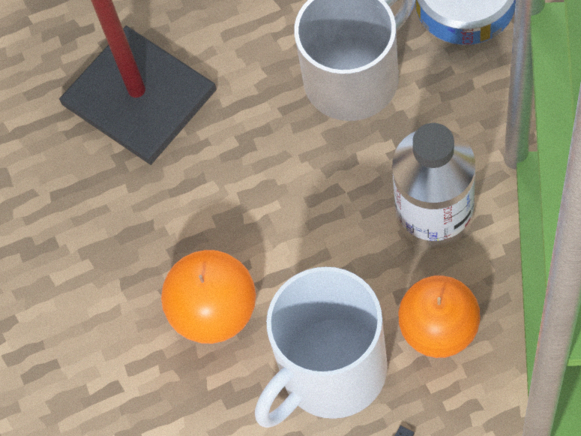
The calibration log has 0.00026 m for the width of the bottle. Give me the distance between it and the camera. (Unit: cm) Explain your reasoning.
0.00026 m can't be right, so I'll go by the picture.
Physical size ≈ 5.9 cm
Endpoints: (393, 185), (474, 185)
Apparent size = 474 − 393 = 81 px
Focal length ≈ 1530 px
Distance = focal length × physical size / apparent size = 1530 × 5.9 / 81 = 111.4 cm
